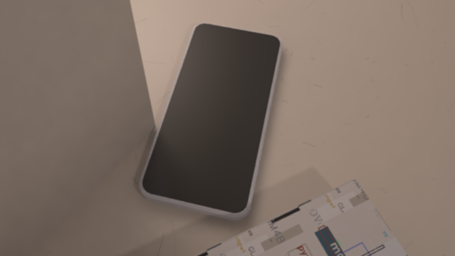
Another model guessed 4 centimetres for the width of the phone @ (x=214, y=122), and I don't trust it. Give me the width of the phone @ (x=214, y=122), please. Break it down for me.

Depth ~ 31.6 cm
Edges: (164, 109), (266, 130)
Apparent size = sqrt((266 - 164)**2 + (130 - 109)**2) = 104 px
Focal length ~ 480 px
Actual size = depth * apparent size / focal length = 31.6 * 104 / 480 = 6.8 cm
